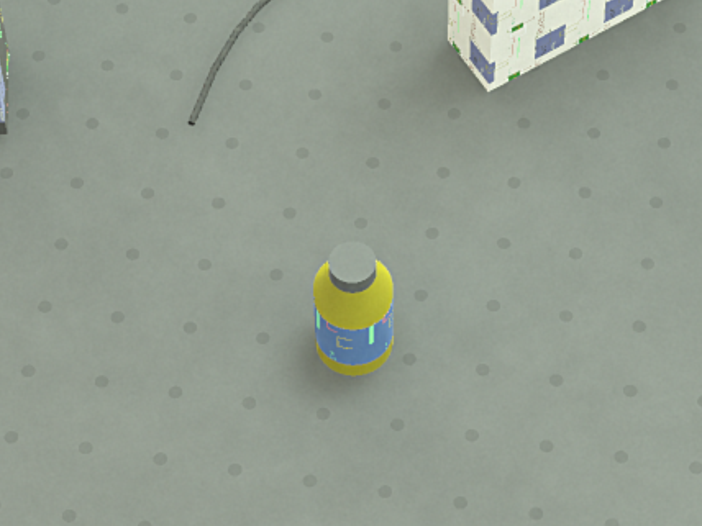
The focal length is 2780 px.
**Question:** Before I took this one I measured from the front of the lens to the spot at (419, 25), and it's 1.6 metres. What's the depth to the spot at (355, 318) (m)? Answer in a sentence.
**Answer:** The spot at (355, 318) has a depth from the camera of 1.43 metres.

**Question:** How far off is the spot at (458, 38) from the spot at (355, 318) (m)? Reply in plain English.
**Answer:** Straight-line distance, the spot at (355, 318) to the spot at (458, 38): 0.22 metres.

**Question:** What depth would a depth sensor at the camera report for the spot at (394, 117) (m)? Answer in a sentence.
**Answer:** The depth at the spot at (394, 117) is 1.57 metres.

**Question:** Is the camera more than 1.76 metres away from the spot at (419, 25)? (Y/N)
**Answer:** N.

